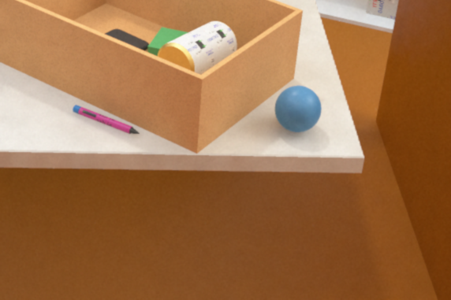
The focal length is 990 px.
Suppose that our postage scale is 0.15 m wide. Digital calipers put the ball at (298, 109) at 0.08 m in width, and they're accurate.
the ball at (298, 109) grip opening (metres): 0.08
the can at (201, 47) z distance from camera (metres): 1.75
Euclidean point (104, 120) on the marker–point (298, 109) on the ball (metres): 0.33
